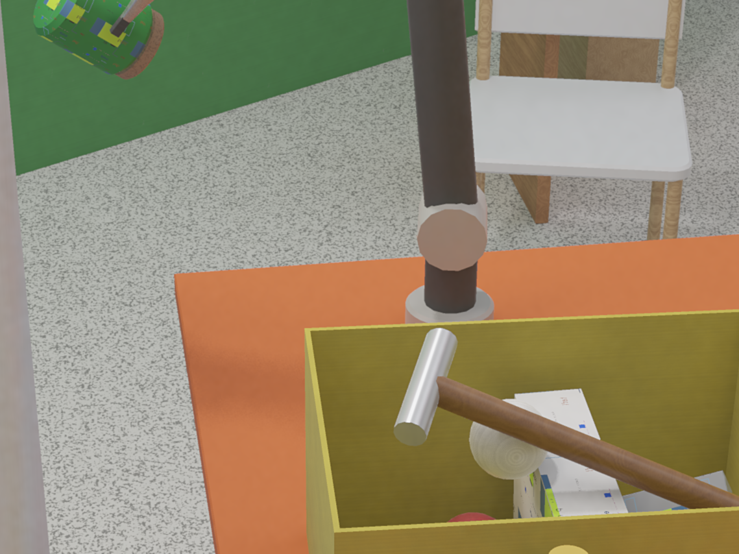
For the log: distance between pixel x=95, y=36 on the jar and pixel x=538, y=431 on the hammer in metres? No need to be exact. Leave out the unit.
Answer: 0.7
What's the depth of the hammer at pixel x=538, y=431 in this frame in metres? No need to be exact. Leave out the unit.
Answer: 1.5
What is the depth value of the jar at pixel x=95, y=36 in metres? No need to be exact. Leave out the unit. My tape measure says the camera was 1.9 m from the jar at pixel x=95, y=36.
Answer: 1.9
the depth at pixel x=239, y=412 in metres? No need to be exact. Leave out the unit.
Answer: 1.9
